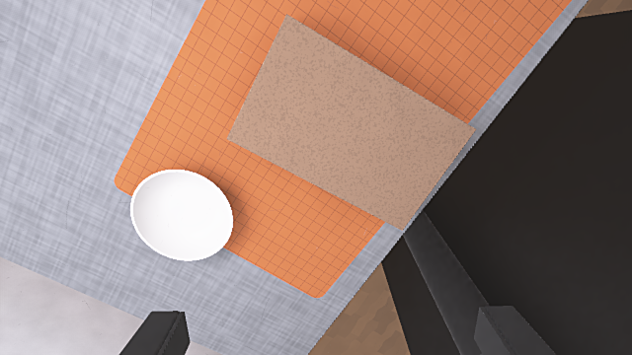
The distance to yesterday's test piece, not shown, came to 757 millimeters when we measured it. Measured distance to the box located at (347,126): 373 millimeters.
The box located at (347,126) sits 373 millimeters from the camera.
